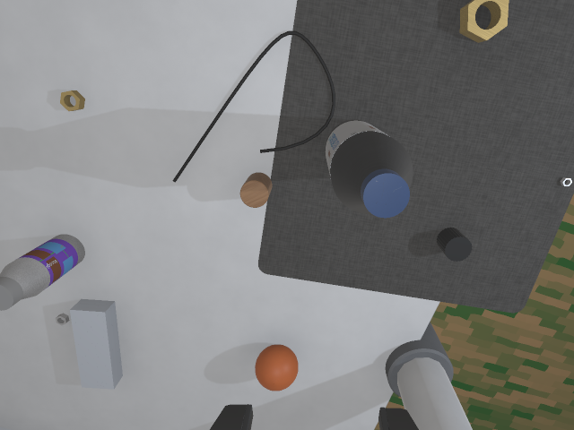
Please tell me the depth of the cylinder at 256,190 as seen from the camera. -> 15.5 inches
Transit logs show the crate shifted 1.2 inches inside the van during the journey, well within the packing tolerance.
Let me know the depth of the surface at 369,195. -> 9.1 inches
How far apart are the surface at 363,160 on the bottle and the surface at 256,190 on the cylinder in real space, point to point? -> 6.3 inches
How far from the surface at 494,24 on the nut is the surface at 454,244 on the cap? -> 9.1 inches
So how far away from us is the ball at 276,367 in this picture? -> 18 inches
